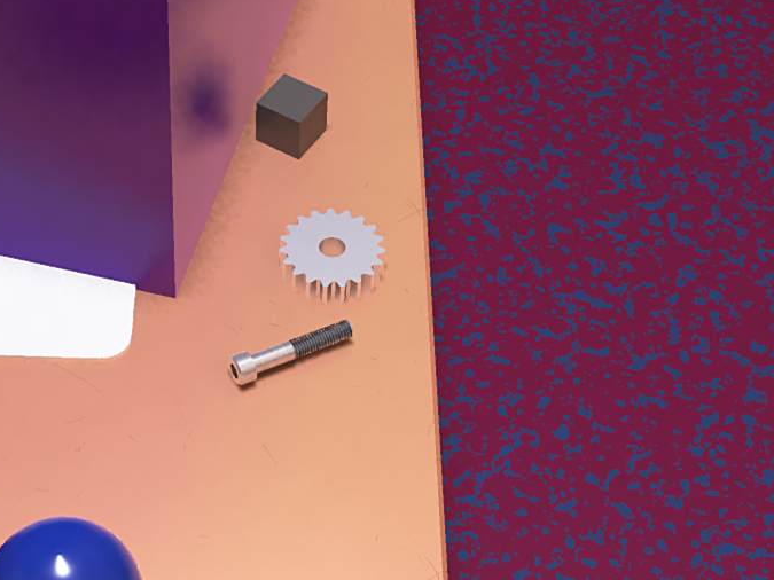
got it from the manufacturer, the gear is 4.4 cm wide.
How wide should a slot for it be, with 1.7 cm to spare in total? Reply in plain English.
That comes to 6.1 cm.
